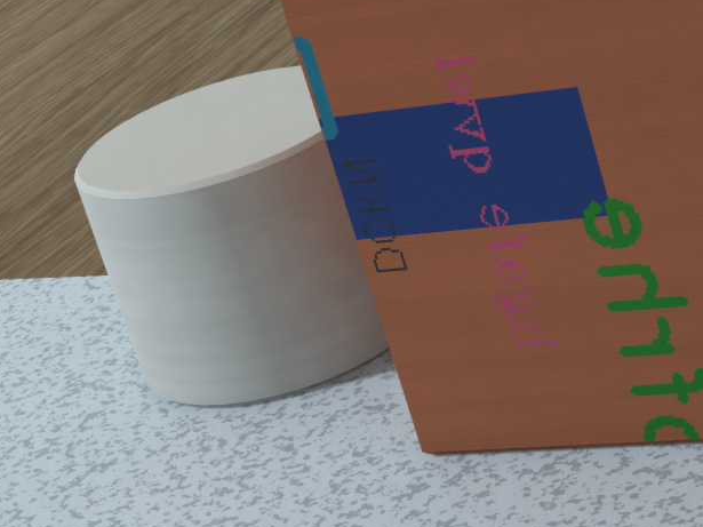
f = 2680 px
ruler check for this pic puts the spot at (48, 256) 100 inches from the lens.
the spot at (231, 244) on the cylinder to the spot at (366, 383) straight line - 1 inch
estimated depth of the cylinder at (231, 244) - 12 inches
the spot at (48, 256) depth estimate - 100 inches
